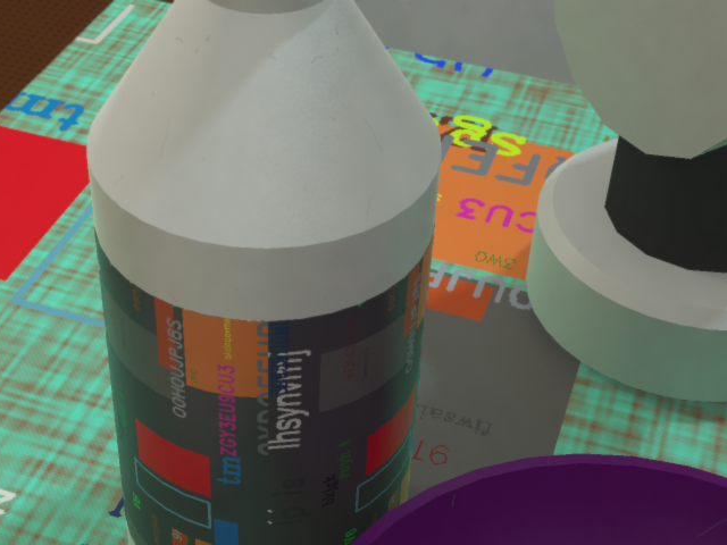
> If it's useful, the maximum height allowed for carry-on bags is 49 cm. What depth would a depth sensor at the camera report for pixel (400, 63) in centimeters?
Roughly 51.7 cm from the viewpoint.
